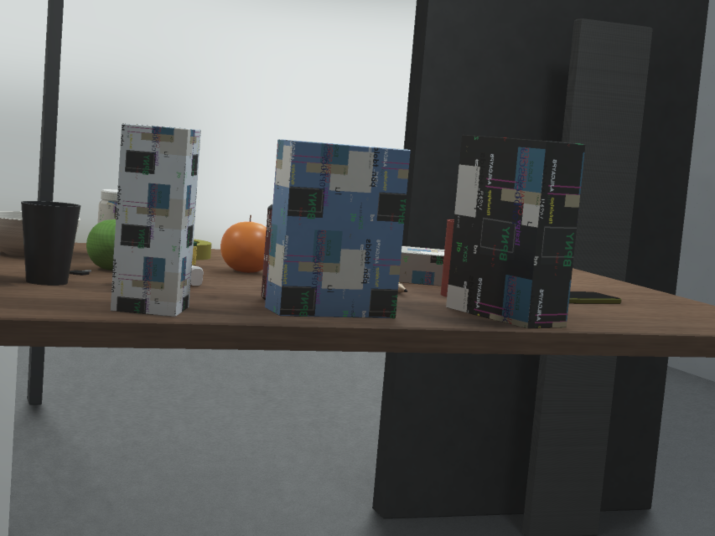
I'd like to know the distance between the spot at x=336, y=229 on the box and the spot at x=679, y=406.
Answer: about 3.82m
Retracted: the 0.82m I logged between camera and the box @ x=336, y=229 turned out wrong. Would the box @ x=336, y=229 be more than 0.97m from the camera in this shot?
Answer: yes
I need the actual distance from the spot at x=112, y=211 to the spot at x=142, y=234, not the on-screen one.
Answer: about 0.52m
